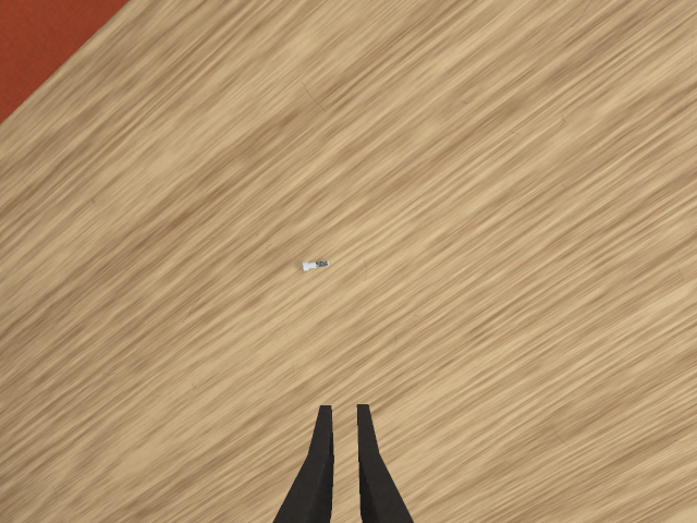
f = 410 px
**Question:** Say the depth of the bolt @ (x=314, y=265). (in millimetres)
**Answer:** 344 mm

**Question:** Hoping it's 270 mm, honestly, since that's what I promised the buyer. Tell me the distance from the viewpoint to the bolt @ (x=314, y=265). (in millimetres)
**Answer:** 344 mm

